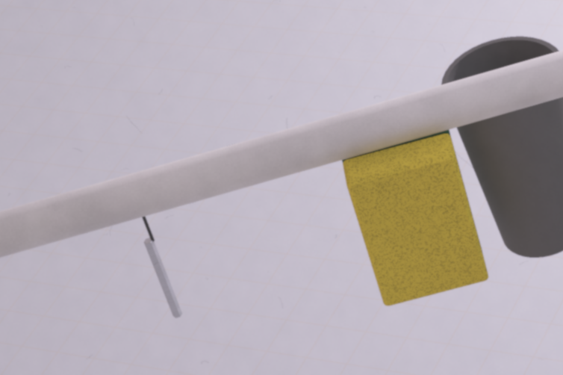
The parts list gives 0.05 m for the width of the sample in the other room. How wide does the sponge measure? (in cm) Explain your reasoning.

Distance ~ 121.7 cm
Edges: (362, 233), (468, 204)
Size in the image = sqrt((468 - 362)**2 + (233 - 204)**2) = 110 px
Focal length ~ 2370 px
True size = distance * size in the image / focal length = 121.7 * 110 / 2370 = 5.6 cm
